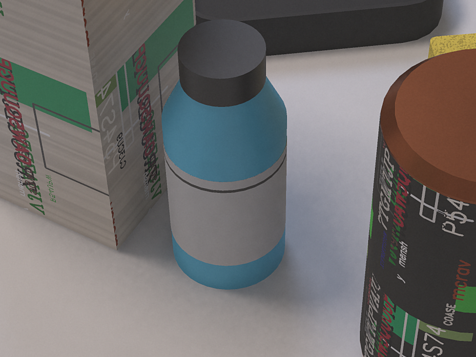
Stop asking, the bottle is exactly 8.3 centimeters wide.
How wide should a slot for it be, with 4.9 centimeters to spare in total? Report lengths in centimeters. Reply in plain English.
It works out to 13.2 centimeters.
